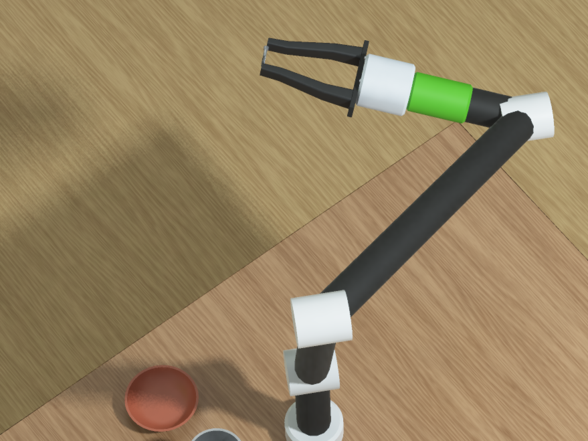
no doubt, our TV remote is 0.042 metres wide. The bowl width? about 0.09 metres
